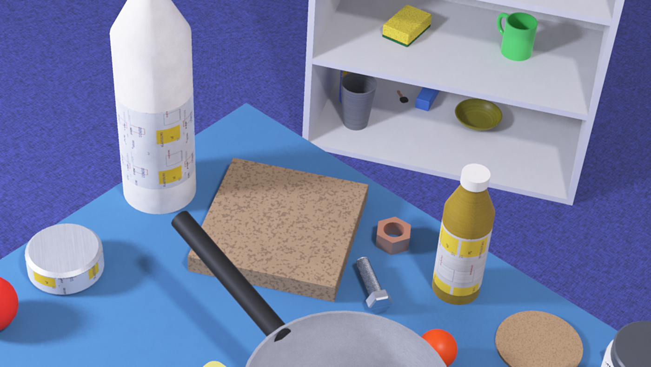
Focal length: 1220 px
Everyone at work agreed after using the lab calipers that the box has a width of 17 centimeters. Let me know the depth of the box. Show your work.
Physical size = 17.0 cm, as given
Edges: (207, 212), (352, 243)
Apparent size = √((352 − 207)² + (243 − 212)²) = 148 px
Depth = focal length × physical size ÷ apparent size = 1220 × 17.0 ÷ 148 = 140.1 cm
